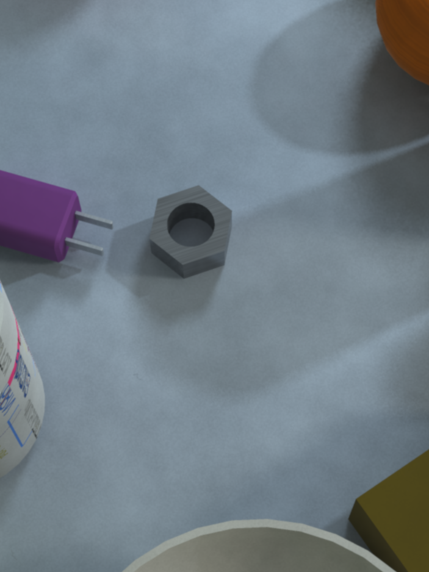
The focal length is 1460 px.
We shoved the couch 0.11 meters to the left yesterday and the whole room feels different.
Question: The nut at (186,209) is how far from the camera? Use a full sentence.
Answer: The z-distance from the camera to the nut at (186,209) is 0.623 meters.

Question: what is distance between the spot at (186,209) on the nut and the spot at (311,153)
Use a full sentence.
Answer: The spot at (186,209) on the nut and the spot at (311,153) are 0.064 meters apart.

